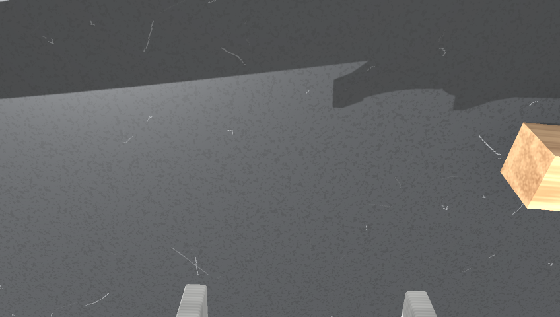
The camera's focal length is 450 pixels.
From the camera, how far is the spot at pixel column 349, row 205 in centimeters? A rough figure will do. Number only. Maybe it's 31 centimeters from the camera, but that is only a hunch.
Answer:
30
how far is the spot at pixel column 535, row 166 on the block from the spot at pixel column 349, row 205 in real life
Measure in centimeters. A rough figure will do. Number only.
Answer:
11
